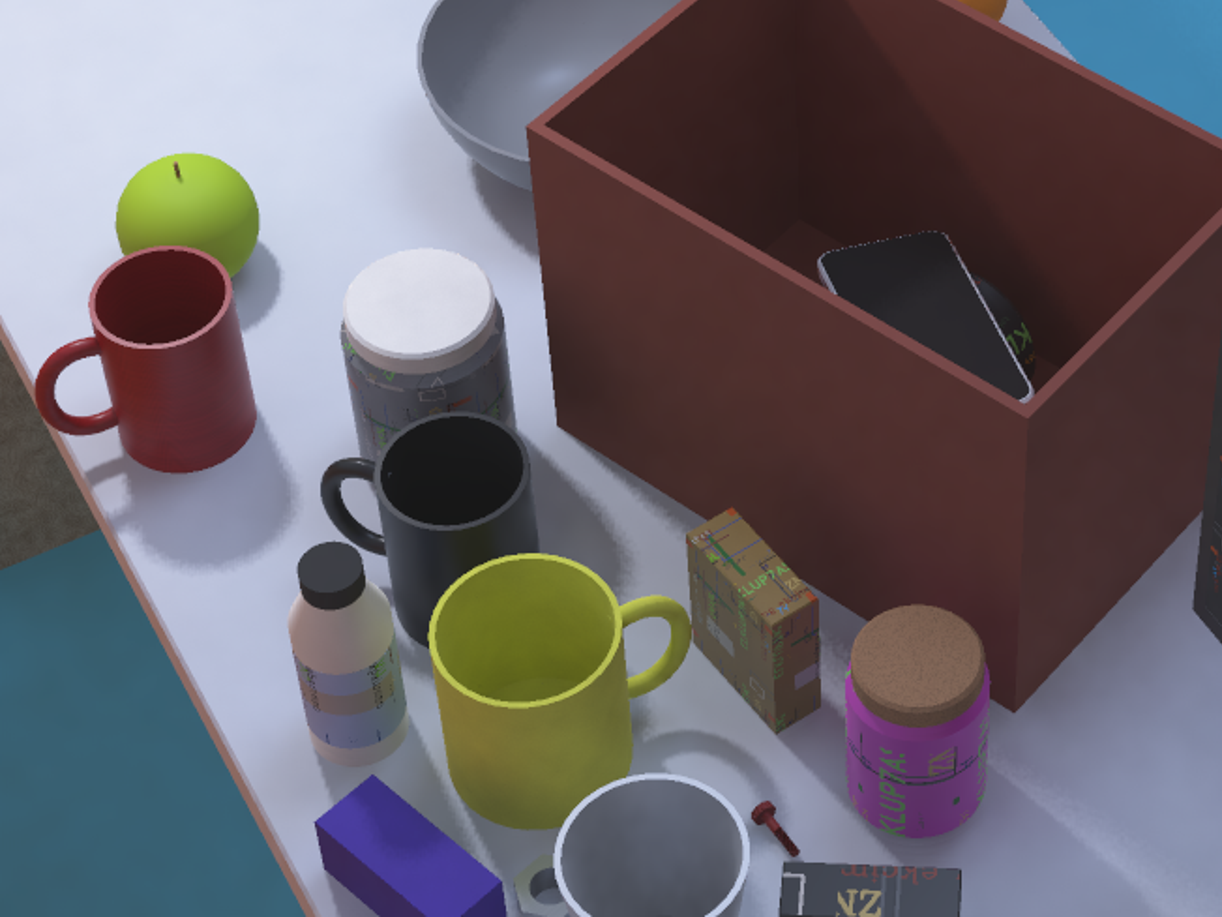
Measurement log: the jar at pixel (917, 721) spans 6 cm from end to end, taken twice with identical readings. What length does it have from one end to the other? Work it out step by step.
Real span = 6.0 cm (your figure)
Answer: 6.0 cm
